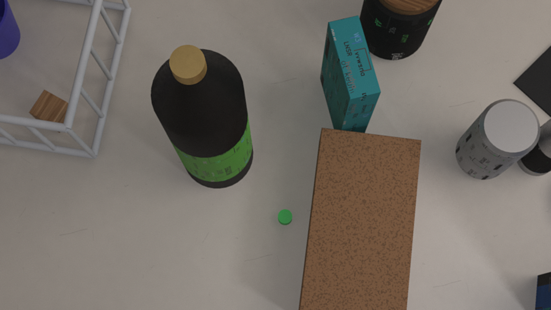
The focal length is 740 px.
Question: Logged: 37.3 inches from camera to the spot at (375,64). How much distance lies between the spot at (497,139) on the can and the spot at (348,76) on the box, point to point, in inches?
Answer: 7 inches

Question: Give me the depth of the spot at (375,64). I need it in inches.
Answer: 37.3 inches

